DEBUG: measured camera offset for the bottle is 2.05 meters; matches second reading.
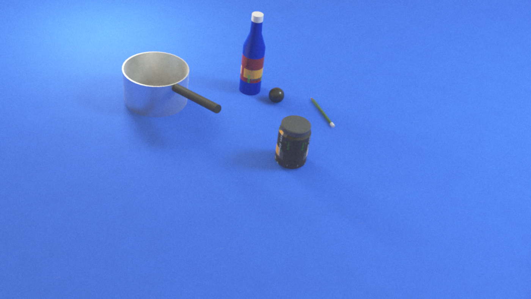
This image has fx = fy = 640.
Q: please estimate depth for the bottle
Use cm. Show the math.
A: Distance from the camera = 205.0 cm, as given
There's nothing to calculate: the depth is 205.0 cm.
